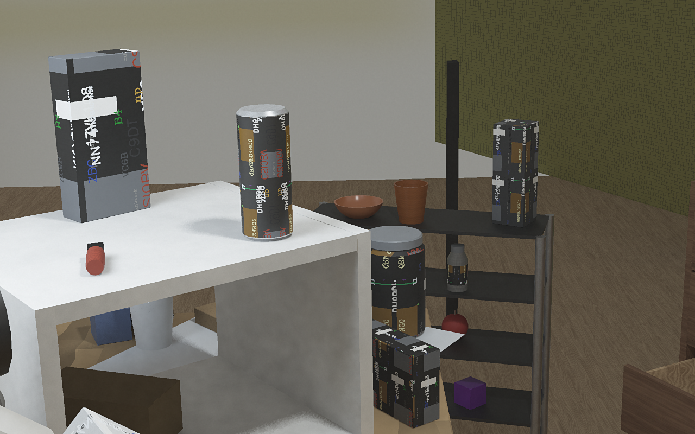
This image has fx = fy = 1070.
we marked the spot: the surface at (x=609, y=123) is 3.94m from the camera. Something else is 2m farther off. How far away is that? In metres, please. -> 5.94m.
